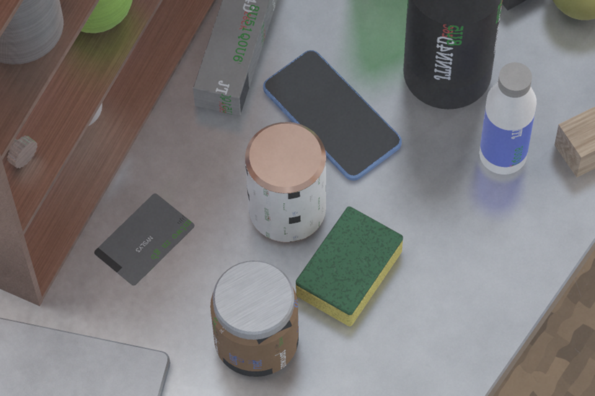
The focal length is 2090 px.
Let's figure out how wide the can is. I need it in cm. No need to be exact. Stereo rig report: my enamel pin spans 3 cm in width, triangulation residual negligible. 7 cm.
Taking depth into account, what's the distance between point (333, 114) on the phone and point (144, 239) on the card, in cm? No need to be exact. 22 cm.
